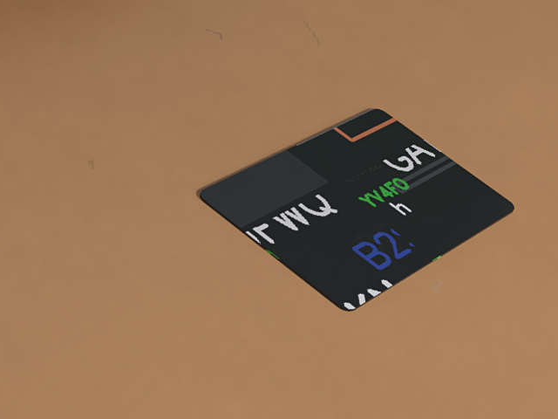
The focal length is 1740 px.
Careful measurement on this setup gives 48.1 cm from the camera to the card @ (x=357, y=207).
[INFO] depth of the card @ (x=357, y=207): 48.1 cm.
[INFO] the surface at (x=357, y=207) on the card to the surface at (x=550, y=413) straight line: 8.2 cm.
